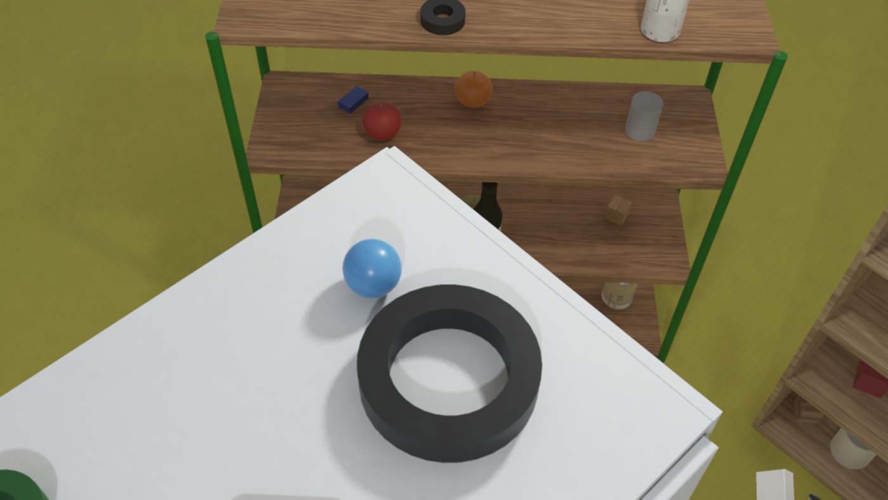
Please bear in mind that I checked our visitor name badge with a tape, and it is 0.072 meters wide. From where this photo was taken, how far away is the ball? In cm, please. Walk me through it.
Actual span ≈ 3.9 cm
Opposite edges: (351, 289), (393, 247)
Span in pixels = √((393 − 351)² + (289 − 247)²) = 59 px
Focal length ≈ 910 px
Distance from the camera = focal length × actual span ÷ span in pixels = 910 × 3.9 ÷ 59 = 60.2 cm
